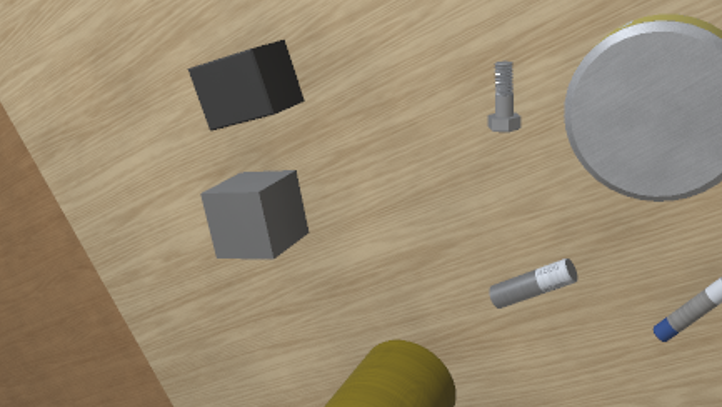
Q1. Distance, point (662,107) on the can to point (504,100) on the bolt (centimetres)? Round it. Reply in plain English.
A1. About 8cm, straight-line.

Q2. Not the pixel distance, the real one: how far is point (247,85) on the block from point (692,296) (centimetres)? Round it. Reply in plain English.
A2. Straight line: 27cm.

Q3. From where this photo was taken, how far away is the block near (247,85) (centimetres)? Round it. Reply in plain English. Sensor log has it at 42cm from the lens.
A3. 42cm.

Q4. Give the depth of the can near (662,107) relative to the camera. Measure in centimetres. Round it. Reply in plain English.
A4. That's 33cm.

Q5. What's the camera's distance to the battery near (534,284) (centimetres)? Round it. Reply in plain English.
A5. It's 41cm away.

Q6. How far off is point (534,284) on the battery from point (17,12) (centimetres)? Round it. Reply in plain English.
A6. 40cm

